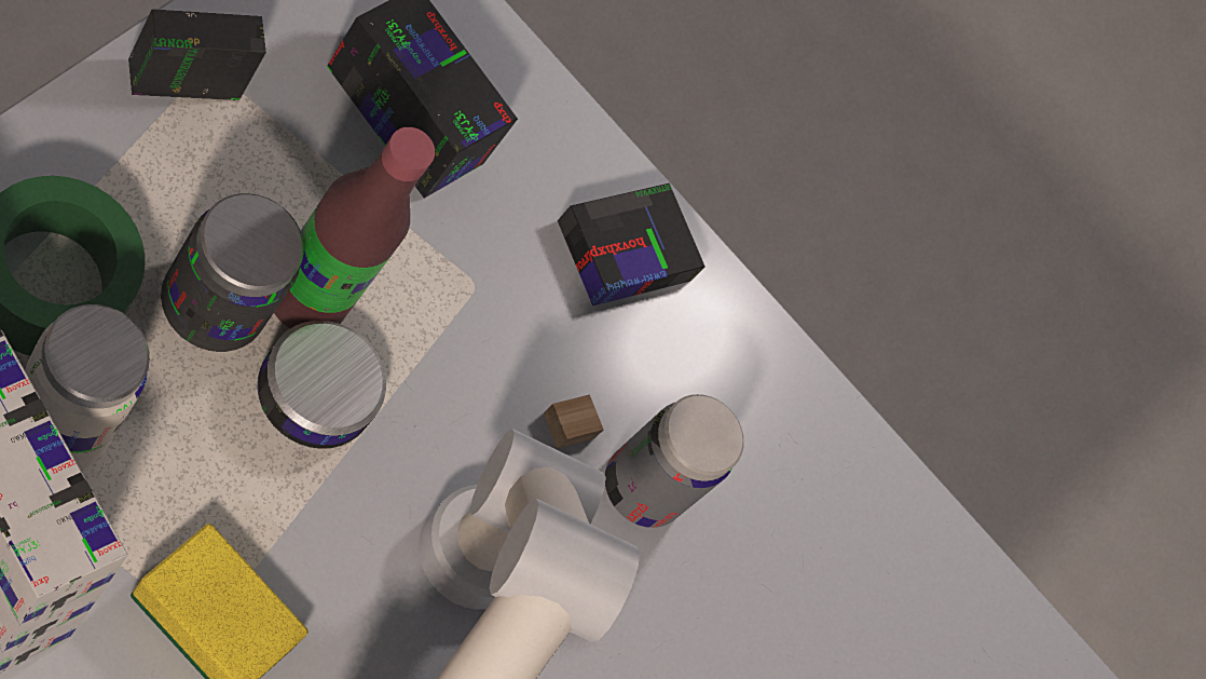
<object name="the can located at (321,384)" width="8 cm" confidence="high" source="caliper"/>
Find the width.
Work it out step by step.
Physical size ≈ 8.0 cm (given)
Answer: 8.0 cm
